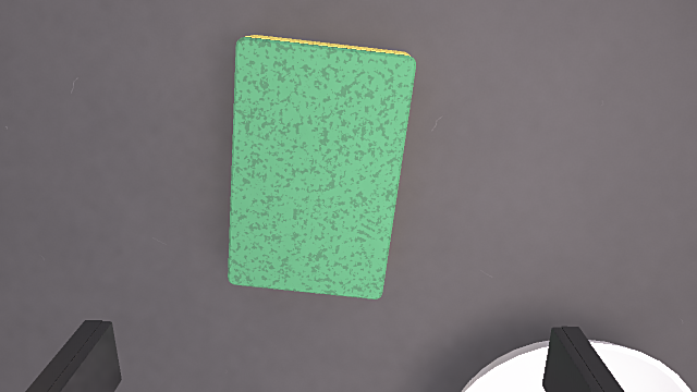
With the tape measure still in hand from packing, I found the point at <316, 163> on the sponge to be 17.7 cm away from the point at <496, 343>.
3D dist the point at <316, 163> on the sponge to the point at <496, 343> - 17.7 cm
